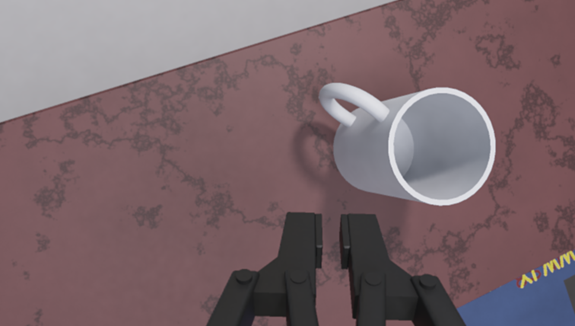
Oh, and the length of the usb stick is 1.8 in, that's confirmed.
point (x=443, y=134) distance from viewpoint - 14.1 in
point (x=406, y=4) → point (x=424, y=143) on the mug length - 4.5 in
